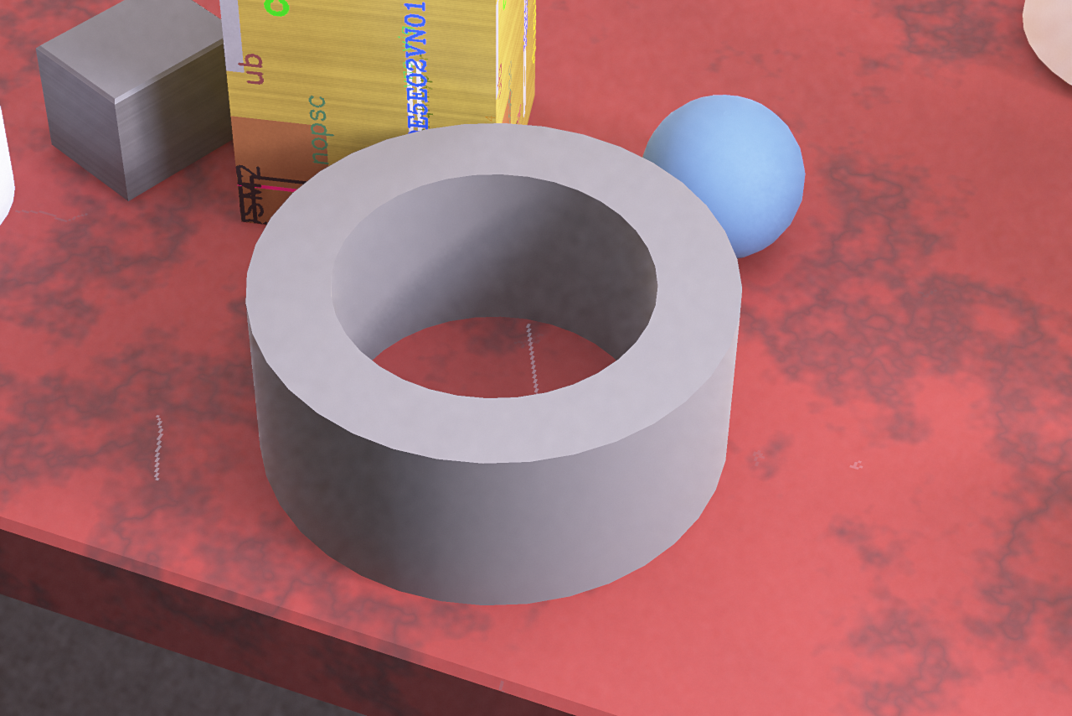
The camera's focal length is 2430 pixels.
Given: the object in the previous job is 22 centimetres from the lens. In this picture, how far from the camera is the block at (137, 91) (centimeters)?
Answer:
About 63.4 centimetres.
